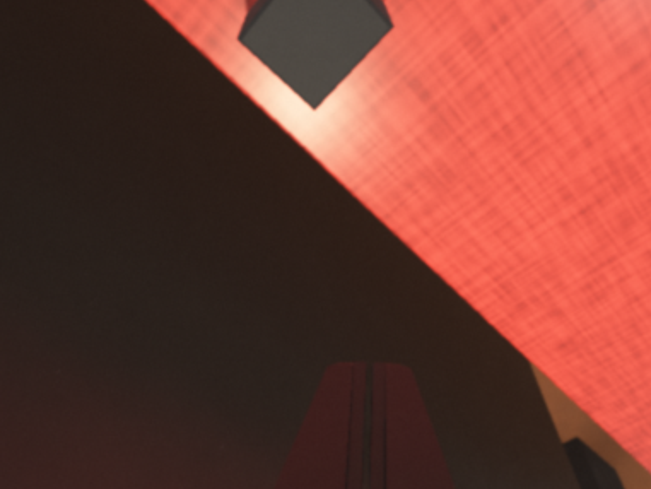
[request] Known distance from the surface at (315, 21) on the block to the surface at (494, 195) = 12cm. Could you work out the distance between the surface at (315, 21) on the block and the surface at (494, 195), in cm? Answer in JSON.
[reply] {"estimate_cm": 12}
